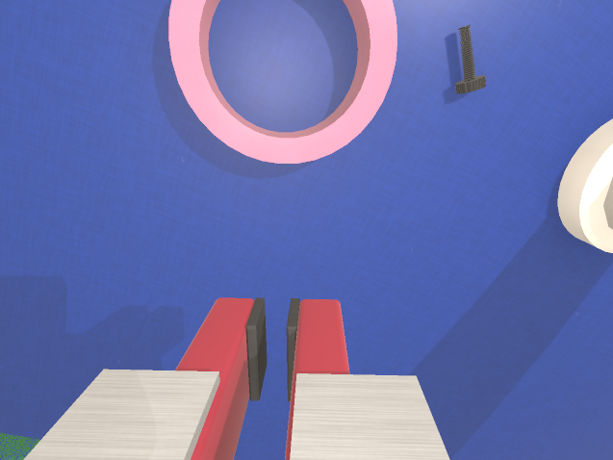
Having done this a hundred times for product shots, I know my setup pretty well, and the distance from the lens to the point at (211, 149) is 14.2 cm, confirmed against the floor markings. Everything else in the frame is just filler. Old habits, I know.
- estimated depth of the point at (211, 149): 14.2 cm
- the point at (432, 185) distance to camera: 15.8 cm
